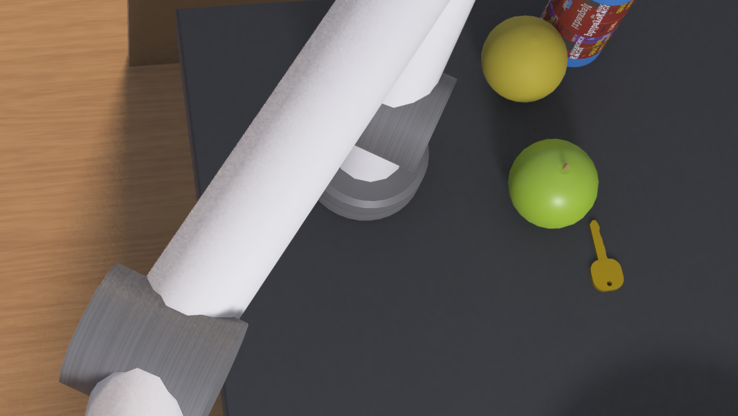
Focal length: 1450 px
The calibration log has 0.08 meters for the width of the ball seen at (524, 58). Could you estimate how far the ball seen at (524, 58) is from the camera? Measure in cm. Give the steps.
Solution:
Physical size ≈ 8.0 cm (your figure)
Edges: (481, 59), (567, 59)
Size in the image = 567 - 481 = 86 px
Distance = focal length × physical size / size in the image = 1450 × 8.0 / 86 = 134.9 cm
